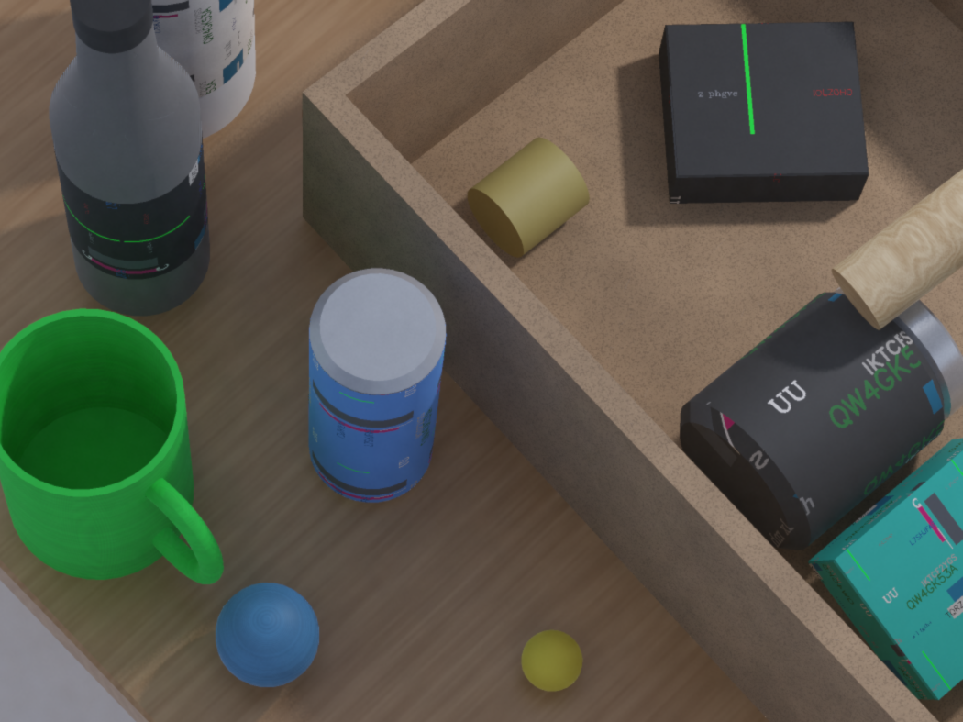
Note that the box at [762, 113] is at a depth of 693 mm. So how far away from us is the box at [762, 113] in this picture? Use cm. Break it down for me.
Depth = 69.3 cm (from the question)
No estimate is needed, so the answer is 69.3 cm.
